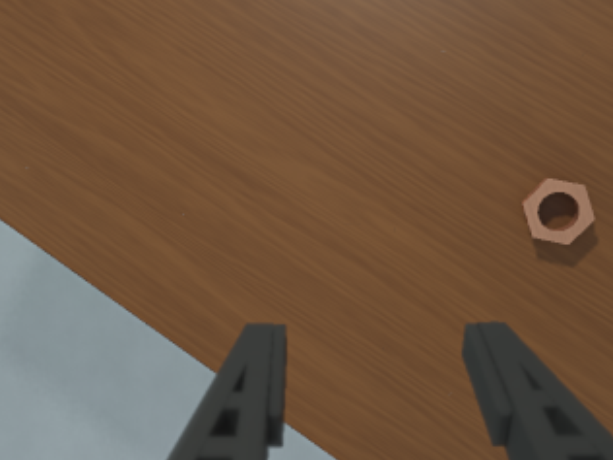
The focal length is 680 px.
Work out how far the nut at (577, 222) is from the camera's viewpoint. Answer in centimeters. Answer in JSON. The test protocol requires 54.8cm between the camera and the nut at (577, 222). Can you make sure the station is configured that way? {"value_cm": 28.6}
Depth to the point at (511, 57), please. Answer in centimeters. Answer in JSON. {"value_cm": 30.1}
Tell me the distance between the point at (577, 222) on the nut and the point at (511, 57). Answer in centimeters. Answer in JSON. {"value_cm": 7.7}
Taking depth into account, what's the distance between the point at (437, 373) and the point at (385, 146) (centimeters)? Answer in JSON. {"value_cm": 11}
